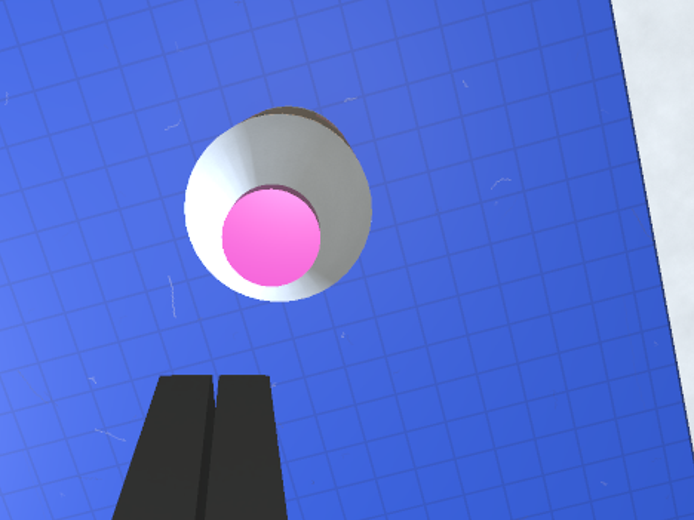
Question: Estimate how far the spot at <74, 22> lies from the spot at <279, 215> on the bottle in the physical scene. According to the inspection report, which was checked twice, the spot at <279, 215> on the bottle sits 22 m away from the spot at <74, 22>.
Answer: I think there's been a mix-up: it looks like 22.5 centimeters, not 22 m.

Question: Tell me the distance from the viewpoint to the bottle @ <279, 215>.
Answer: 25.7 centimeters

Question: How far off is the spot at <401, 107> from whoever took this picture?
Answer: 43.6 centimeters

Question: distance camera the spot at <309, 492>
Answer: 47.7 centimeters

